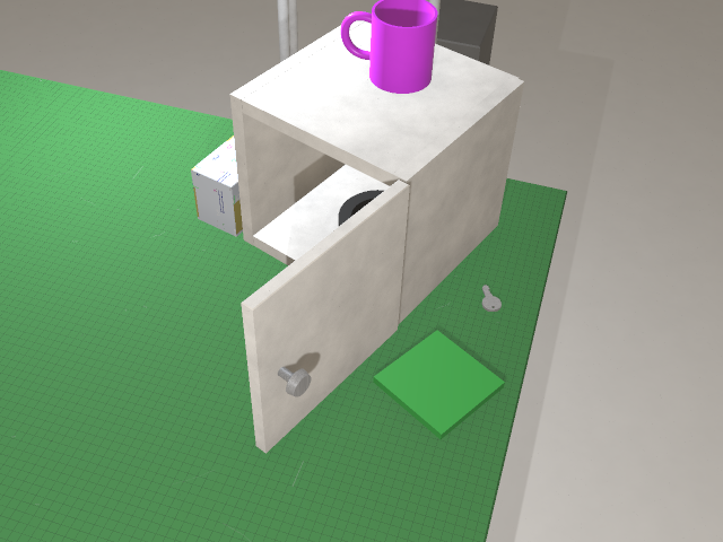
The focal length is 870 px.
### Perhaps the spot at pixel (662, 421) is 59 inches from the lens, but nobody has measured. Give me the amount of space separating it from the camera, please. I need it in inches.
70.1 inches

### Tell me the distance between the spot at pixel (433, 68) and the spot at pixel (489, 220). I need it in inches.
8.6 inches

